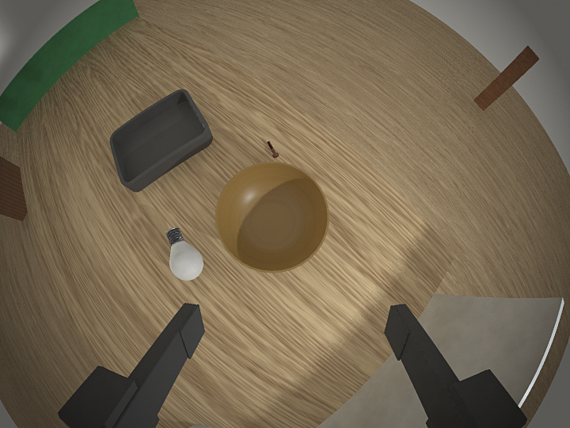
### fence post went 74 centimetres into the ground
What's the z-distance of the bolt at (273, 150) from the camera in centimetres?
Its depth is about 40.3 centimetres.

